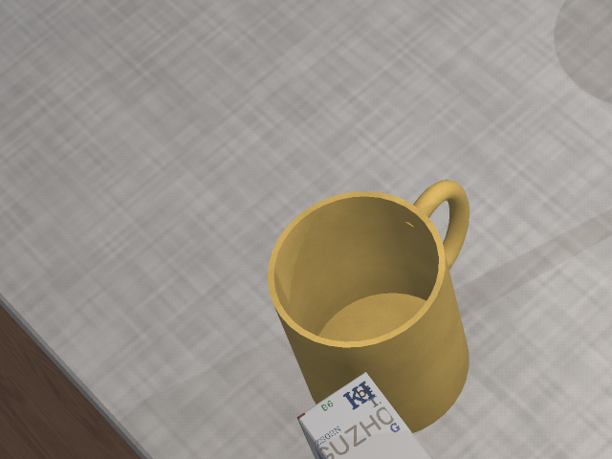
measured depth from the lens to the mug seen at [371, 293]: 966 millimetres
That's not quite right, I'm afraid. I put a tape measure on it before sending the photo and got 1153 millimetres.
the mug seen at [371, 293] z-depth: 1153 millimetres
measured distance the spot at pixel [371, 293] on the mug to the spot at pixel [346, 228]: 79 millimetres
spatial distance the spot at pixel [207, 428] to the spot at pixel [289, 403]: 52 millimetres
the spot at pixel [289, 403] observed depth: 1133 millimetres
